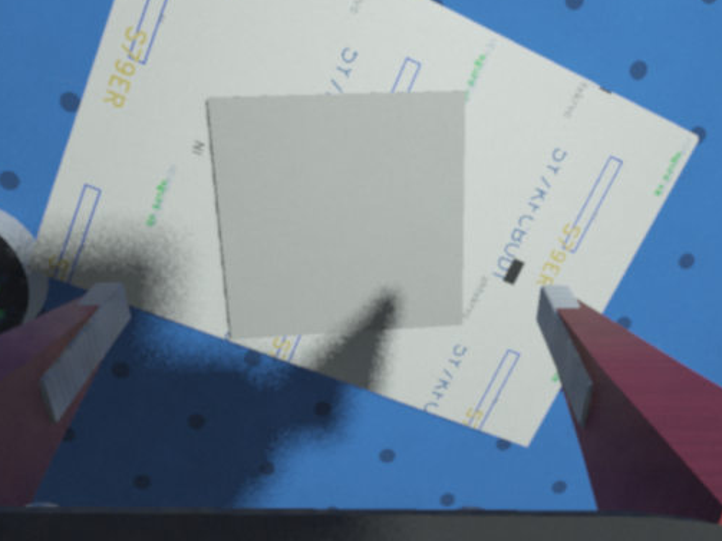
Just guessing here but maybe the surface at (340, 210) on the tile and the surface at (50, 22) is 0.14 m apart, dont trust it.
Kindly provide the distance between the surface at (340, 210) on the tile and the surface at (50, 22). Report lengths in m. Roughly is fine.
0.12 m
